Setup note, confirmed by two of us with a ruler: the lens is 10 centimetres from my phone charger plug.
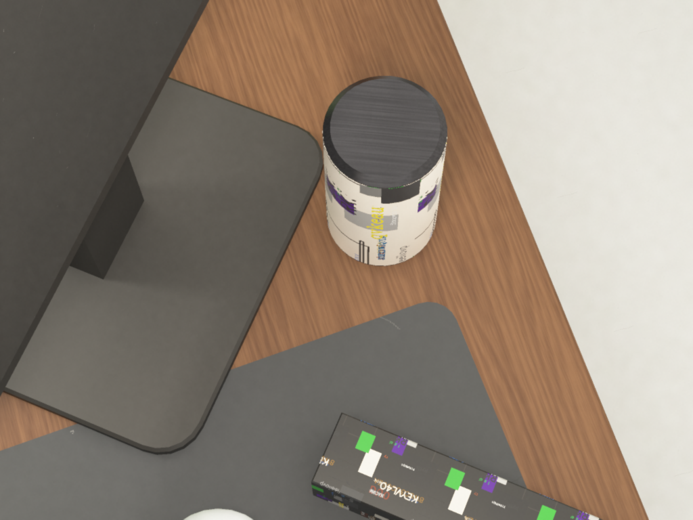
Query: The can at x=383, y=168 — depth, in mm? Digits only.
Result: 723
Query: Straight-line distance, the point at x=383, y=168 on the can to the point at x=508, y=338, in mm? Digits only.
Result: 153
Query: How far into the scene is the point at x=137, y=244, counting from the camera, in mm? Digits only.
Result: 828
